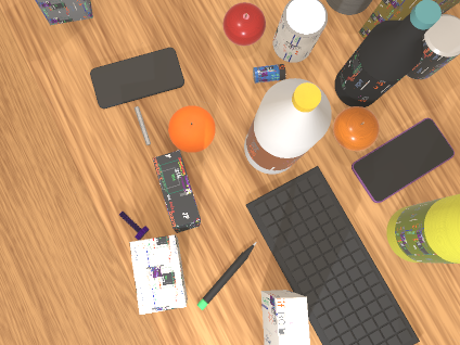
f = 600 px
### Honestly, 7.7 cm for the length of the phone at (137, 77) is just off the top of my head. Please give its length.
Around 14.3 cm long.

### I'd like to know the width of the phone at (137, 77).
It's about 7.1 cm across.

